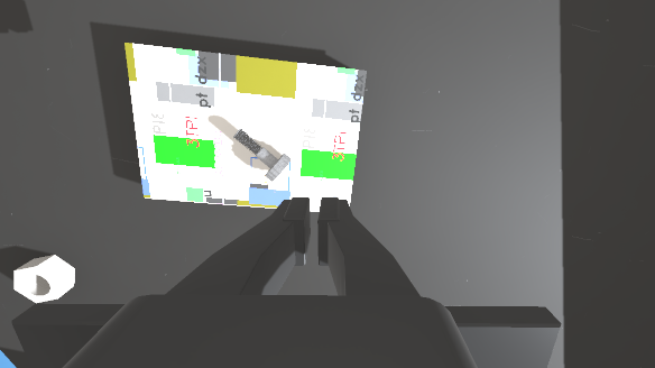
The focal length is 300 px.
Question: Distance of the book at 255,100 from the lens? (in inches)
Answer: 9.3

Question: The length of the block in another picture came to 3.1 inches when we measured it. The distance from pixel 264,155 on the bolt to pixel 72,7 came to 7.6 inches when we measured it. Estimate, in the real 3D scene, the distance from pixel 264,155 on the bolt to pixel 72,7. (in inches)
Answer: 7.6

